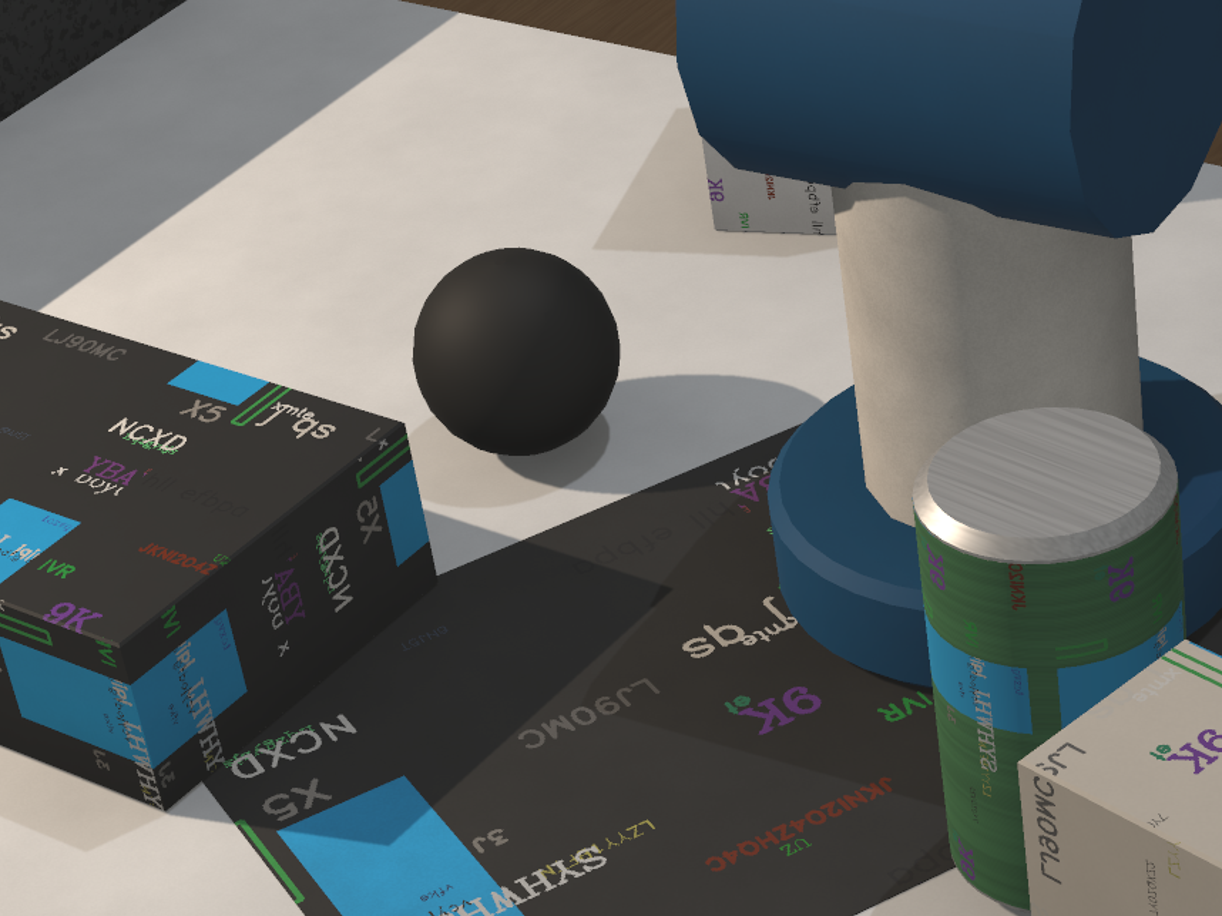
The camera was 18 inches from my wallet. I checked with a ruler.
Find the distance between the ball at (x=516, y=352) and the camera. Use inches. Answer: 42.1
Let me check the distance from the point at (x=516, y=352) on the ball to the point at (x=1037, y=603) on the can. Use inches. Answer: 11.2
